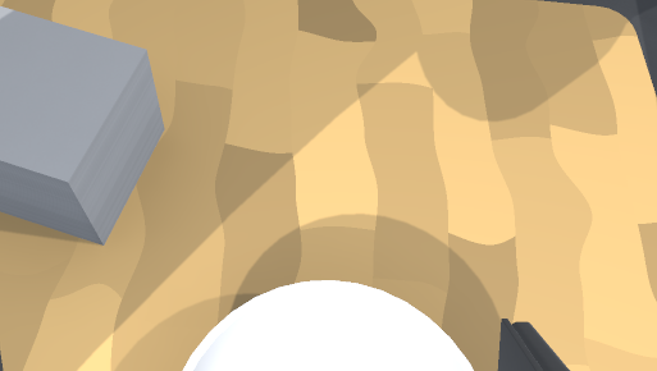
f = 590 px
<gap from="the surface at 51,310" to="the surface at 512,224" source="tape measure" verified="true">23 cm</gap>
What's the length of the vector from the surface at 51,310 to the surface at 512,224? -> 23 cm
